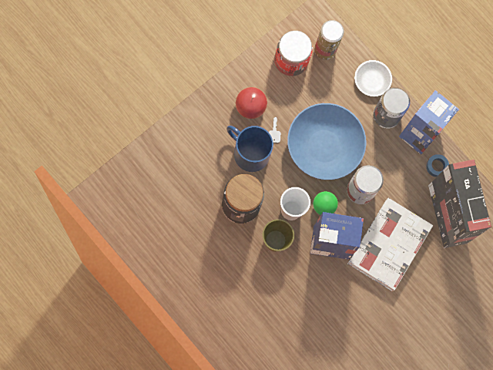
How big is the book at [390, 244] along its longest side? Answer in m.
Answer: 0.18m
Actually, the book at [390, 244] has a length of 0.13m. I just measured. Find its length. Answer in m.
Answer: 0.13m
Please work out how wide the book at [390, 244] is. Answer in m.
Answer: 0.09m
